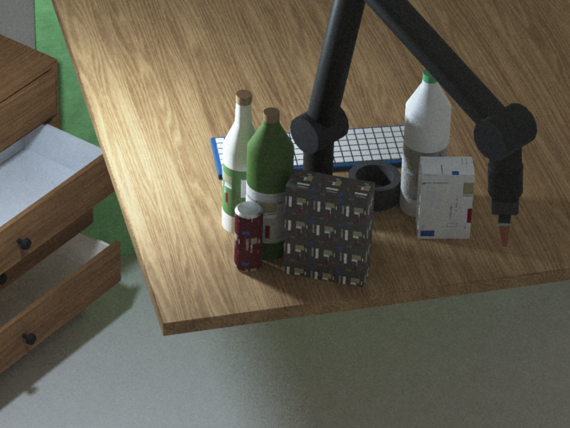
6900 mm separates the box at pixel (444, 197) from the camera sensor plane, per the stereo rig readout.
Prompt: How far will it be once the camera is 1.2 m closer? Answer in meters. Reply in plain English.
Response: Going by the figure you gave, it's 5.7 m.

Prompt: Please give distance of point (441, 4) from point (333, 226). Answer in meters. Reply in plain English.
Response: It comes to 1.46 m.

